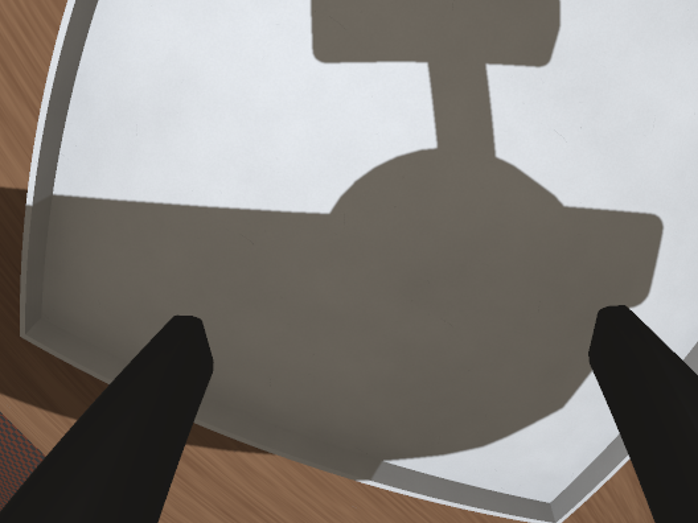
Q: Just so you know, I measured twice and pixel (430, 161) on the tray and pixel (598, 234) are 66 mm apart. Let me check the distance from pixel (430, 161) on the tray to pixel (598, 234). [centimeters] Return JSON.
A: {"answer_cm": 6.6}
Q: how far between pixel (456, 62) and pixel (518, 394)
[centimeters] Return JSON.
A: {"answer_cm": 13.4}
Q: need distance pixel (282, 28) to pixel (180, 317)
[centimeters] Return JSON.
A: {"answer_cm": 9.1}
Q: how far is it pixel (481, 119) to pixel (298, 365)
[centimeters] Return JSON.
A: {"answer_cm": 11.5}
